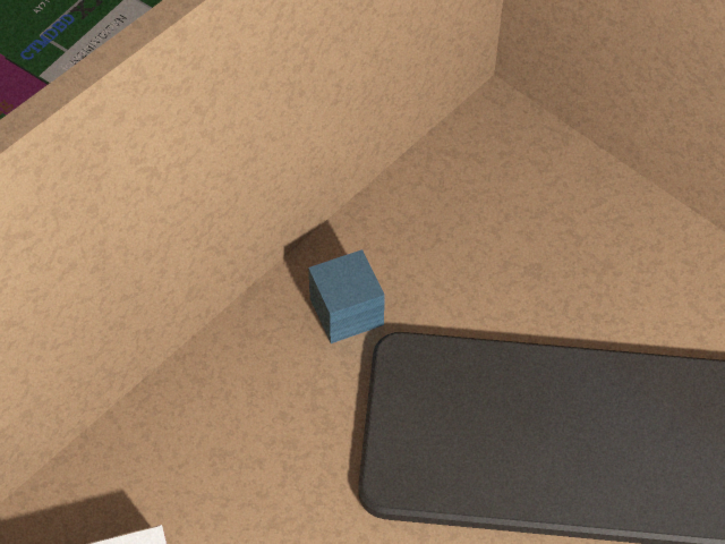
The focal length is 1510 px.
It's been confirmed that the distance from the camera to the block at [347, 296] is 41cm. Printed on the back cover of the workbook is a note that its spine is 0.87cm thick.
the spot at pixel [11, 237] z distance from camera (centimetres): 33
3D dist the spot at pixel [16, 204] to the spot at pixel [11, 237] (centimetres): 1
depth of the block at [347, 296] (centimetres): 41
